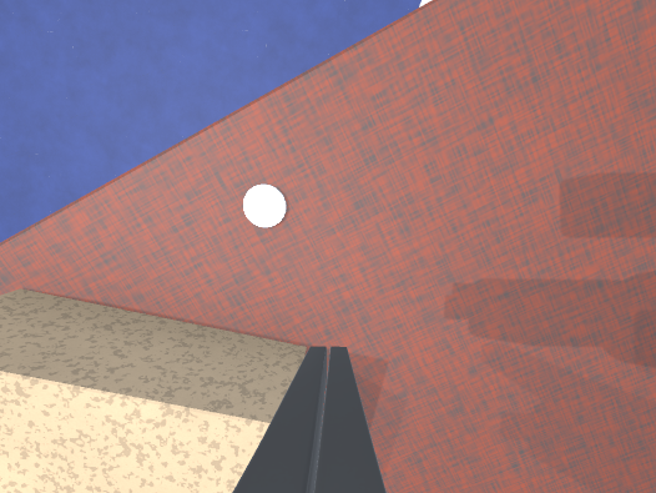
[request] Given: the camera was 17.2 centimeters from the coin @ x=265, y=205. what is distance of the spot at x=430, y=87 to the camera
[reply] 16 centimeters.
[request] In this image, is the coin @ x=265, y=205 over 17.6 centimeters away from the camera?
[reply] No.
